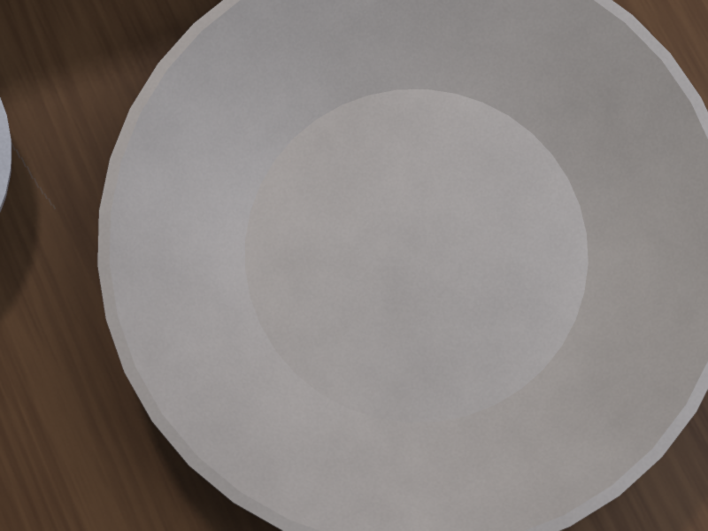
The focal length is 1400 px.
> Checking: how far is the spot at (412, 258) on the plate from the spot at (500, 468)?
61 millimetres
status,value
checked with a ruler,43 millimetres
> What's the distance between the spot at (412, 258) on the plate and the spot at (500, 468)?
43 millimetres
